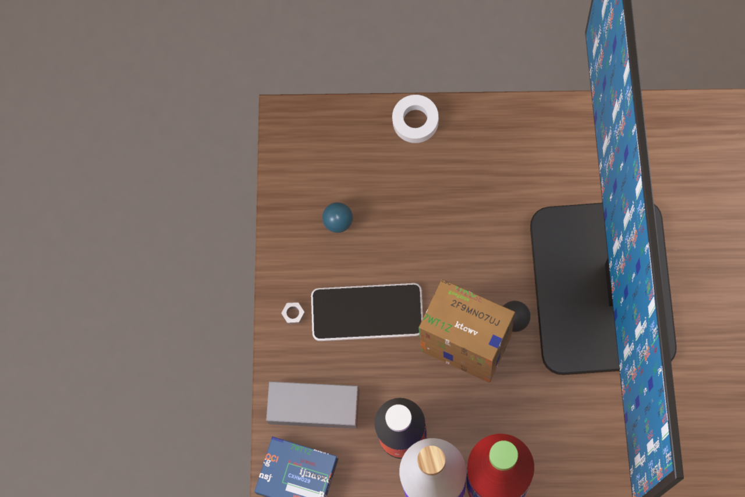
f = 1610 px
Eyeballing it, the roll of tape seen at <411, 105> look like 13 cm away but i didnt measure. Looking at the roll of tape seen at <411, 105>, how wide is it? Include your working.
Distance from the camera ≈ 211.1 cm
Edges: (392, 119), (437, 119)
Span in the image = 437 - 392 = 45 px
Real span = distance from the camera · span in the image / focal length = 211.1 · 45 / 1610 = 5.9 cm
